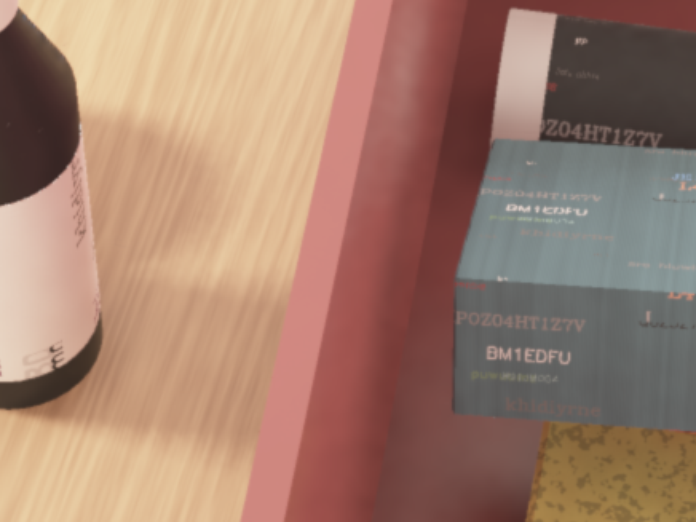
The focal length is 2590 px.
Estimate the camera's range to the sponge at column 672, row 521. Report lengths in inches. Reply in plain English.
Close to 29 inches.

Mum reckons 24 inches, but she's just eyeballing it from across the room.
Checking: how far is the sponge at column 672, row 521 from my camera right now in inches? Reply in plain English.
I'd estimate 29 inches.

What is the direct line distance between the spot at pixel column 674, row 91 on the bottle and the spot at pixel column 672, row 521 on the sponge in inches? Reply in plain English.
My estimate is 6 inches.

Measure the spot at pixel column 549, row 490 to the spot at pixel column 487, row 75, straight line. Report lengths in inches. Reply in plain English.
I'd say 8 inches.

